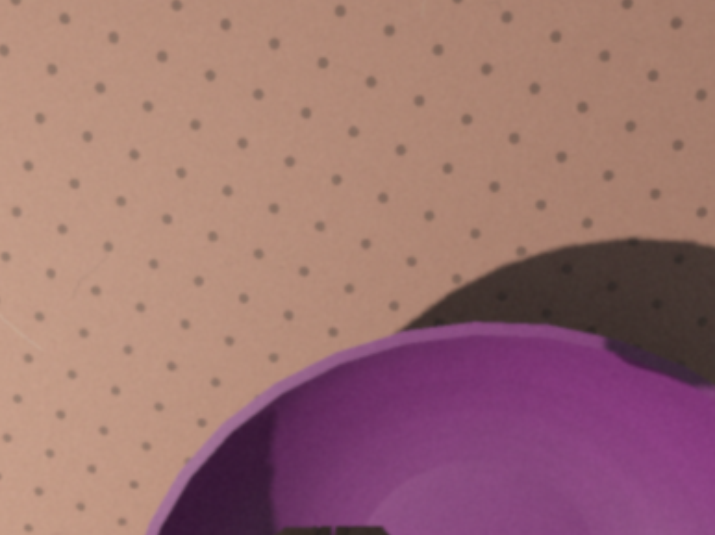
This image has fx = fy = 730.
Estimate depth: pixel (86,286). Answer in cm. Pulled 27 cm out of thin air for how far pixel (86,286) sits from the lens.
Depth: 23 cm.

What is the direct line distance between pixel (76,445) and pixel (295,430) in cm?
I'd say 8 cm.

